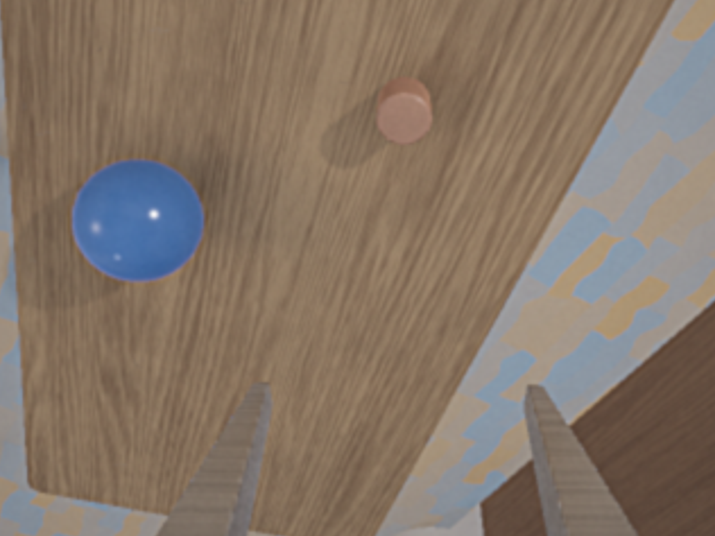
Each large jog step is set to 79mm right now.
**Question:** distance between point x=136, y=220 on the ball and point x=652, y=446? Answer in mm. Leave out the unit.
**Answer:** 1494

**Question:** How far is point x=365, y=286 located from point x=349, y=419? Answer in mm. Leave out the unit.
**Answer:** 115

